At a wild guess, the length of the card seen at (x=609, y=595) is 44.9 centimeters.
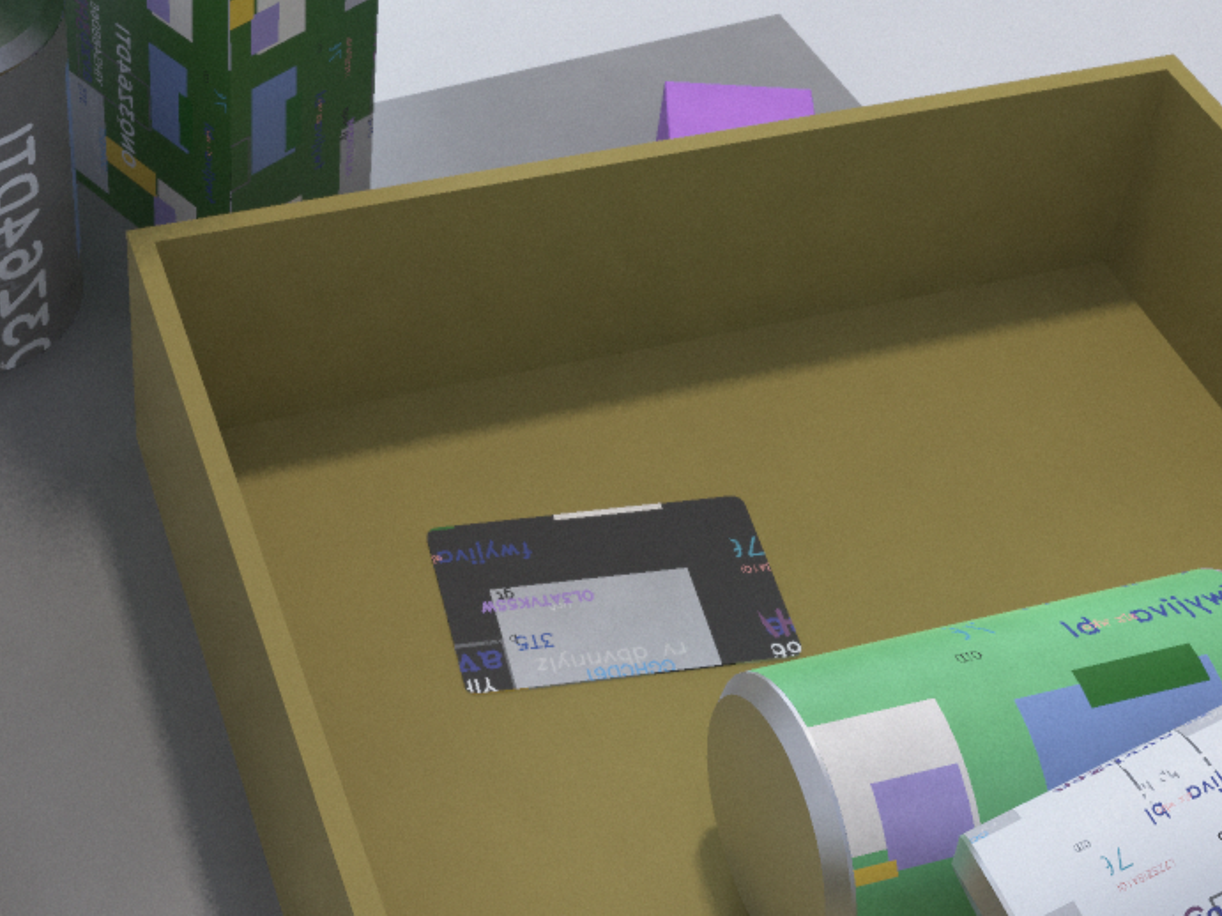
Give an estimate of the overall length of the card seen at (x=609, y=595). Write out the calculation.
Distance from the camera: about 58.1 cm
Opposite edges: (446, 612), (771, 574)
Apparent size = sqrt((771 - 446)^2 + (612 - 574)^2) = 327 px
Focal length: about 2280 px
True size = distance from the camera * apparent size / focal length = 58.1 * 327 / 2280 = 8.3 cm
